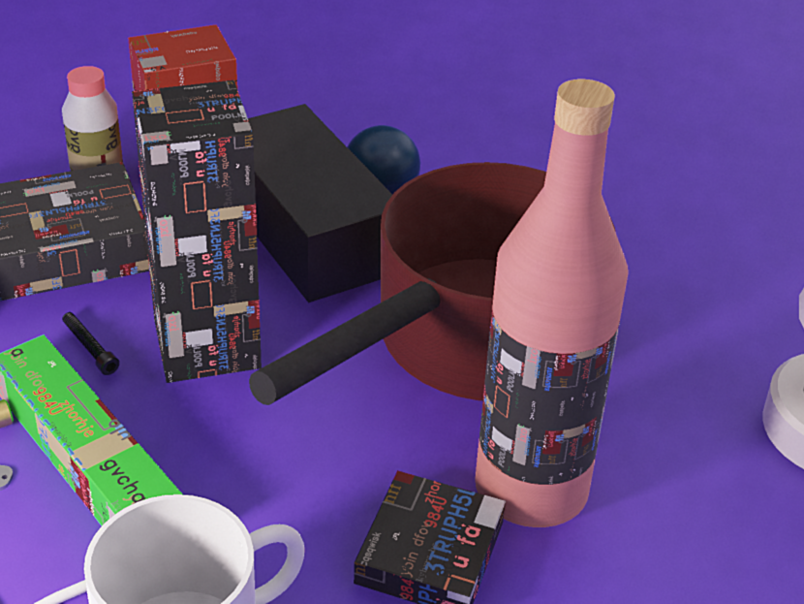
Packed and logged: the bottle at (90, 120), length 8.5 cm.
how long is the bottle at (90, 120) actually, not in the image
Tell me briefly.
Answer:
8.5 cm end to end.
